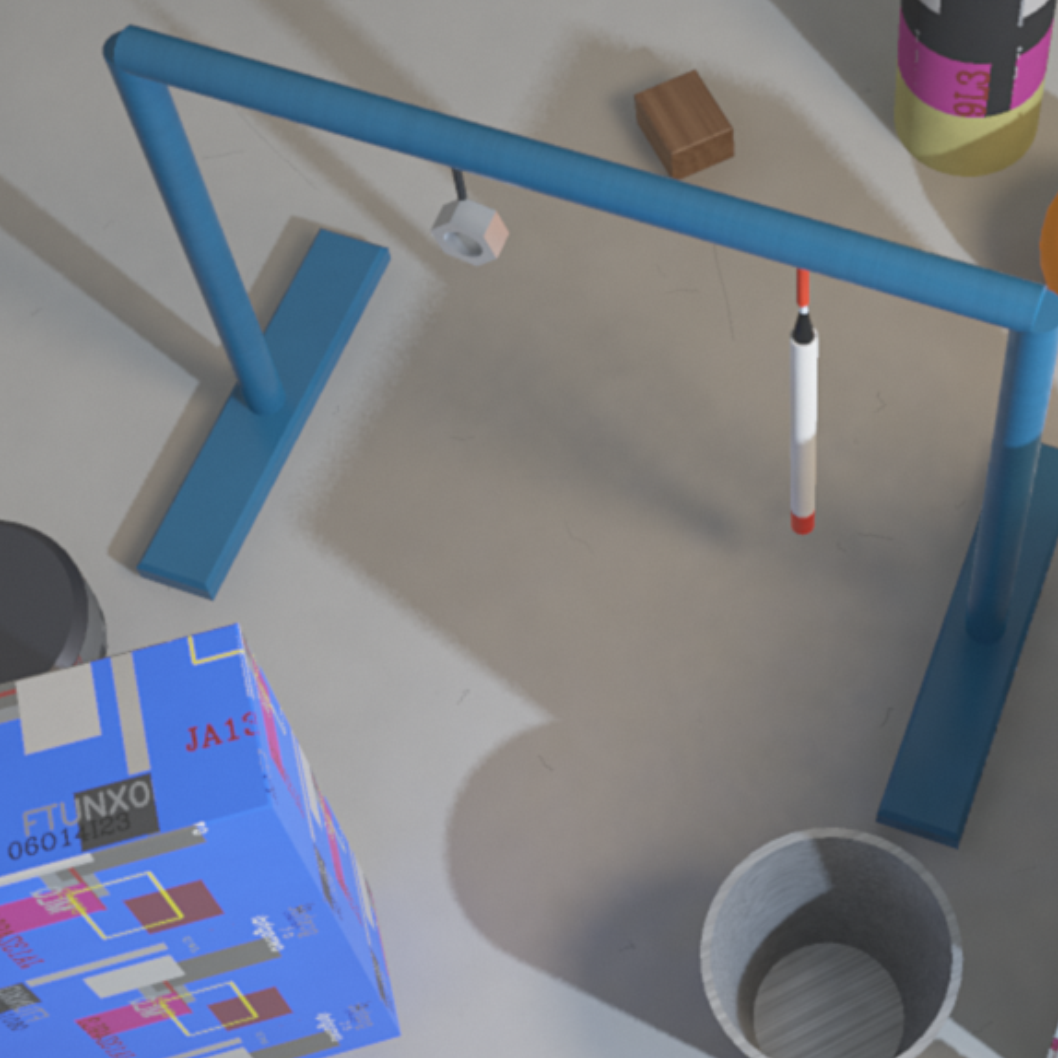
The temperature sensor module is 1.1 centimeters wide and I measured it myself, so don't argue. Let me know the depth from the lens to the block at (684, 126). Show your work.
True span ≈ 3.2 cm
Opposite edges: (651, 145), (717, 105)
Apparent span = √((717 − 651)² + (145 − 105)²) = 77 px
Focal length ≈ 2320 px
Depth = focal length × true span / apparent span = 2320 × 3.2 / 77 = 96.4 cm
